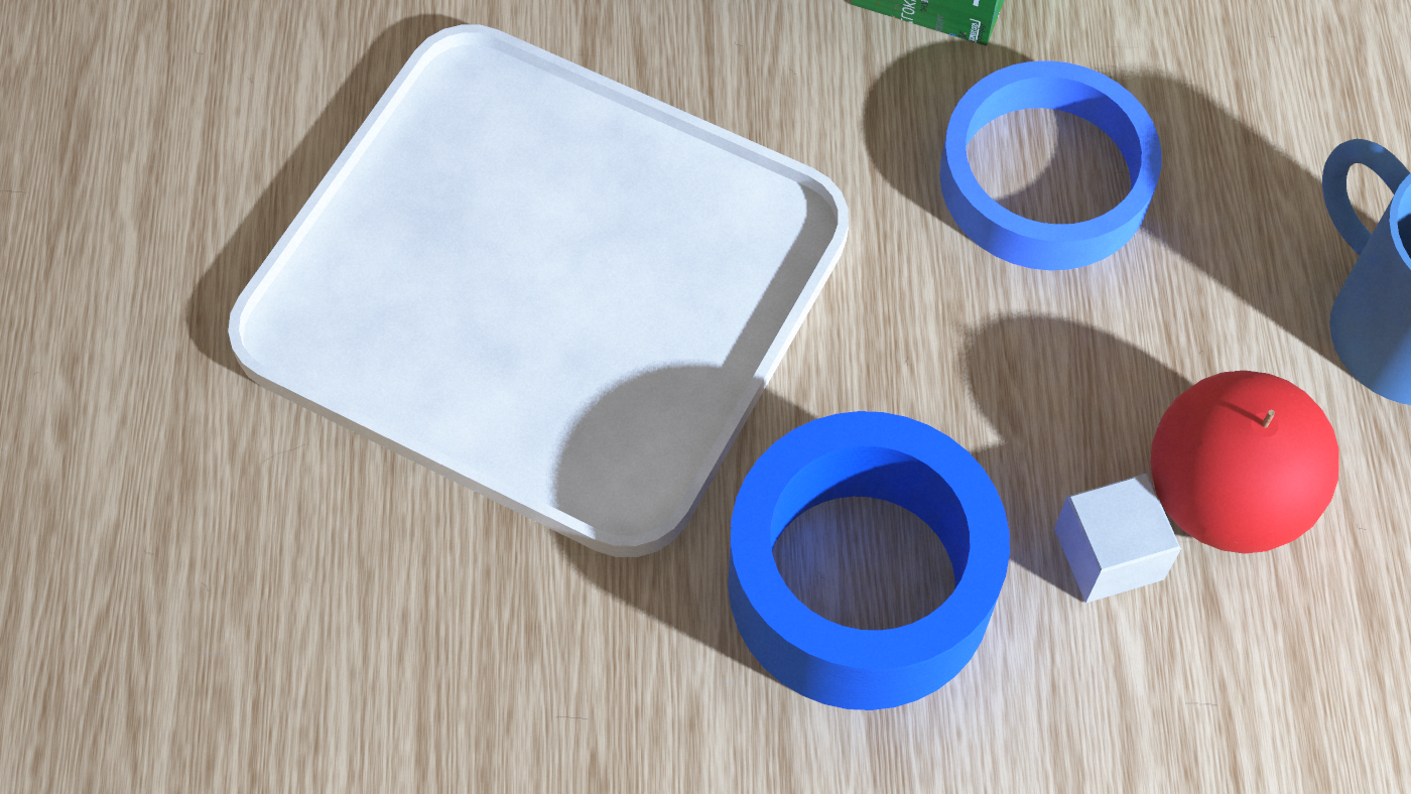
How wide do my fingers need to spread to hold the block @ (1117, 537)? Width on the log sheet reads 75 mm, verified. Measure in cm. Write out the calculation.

Physical size = 7.5 cm, as given
There's nothing to calculate: the width is 7.5 cm.
